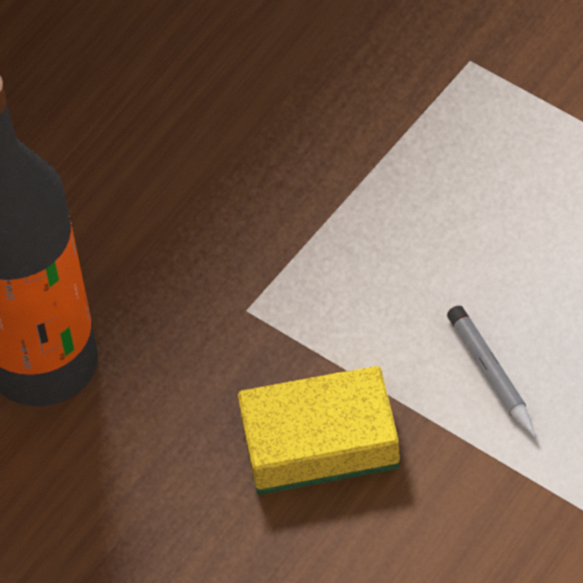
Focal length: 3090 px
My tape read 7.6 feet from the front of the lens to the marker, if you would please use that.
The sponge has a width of 0.4 feet.
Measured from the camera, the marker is 7.6 feet away.
